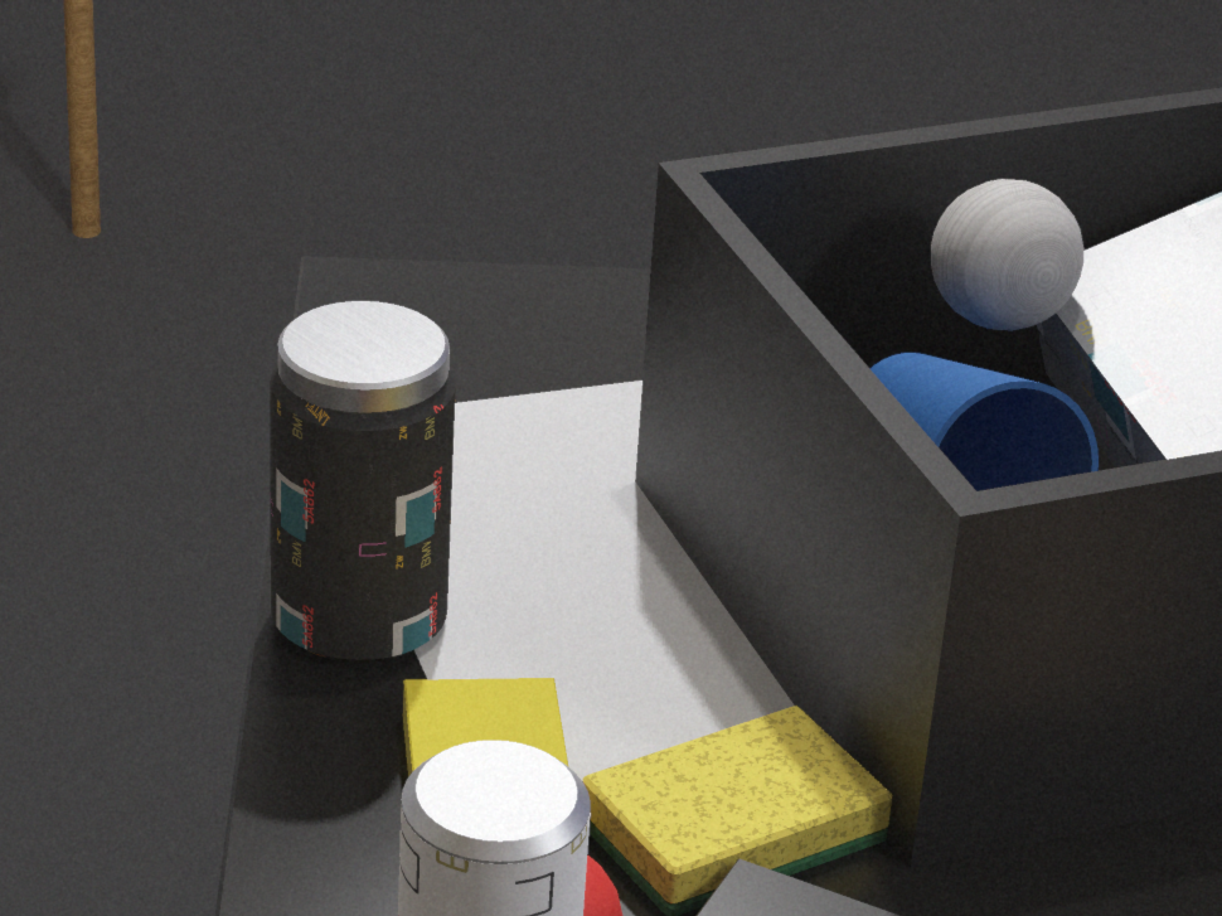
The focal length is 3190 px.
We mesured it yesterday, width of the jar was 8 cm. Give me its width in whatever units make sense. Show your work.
Physical span ≈ 8.0 cm (as stated)
Answer: 8.0 cm
